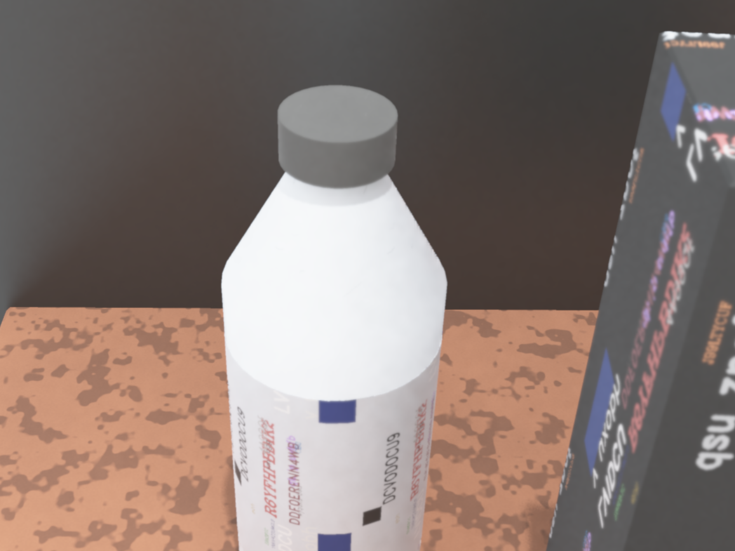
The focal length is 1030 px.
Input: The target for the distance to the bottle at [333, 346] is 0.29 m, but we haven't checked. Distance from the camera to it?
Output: 0.264 m
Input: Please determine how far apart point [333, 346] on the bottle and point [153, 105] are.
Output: 0.179 m
